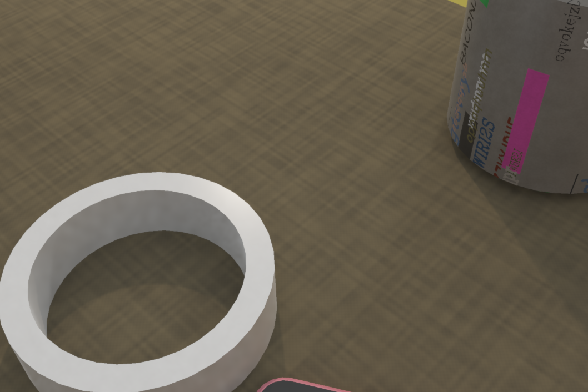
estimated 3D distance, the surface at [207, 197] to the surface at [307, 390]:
8.2 cm
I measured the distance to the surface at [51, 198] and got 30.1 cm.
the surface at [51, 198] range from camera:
30.1 cm
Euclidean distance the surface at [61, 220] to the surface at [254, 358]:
9 cm
